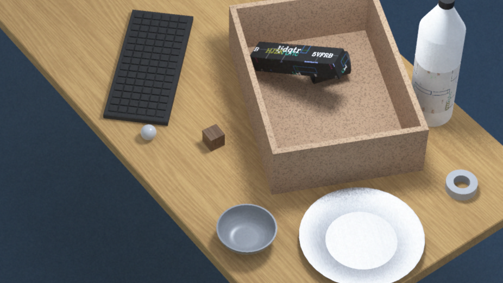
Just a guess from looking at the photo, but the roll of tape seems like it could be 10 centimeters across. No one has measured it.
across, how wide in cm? 6 cm
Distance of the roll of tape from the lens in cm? 295 cm
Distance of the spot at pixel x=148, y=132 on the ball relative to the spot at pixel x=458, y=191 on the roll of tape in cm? 61 cm
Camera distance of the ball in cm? 304 cm
